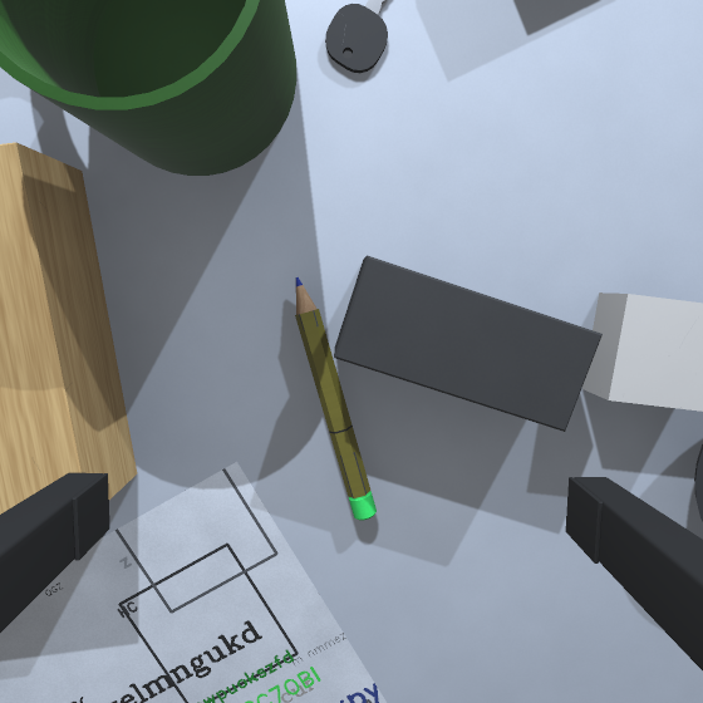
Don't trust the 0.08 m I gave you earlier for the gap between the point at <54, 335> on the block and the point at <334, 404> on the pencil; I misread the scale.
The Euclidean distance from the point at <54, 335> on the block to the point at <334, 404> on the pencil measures 0.102 m.
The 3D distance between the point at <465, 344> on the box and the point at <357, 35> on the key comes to 0.124 m.
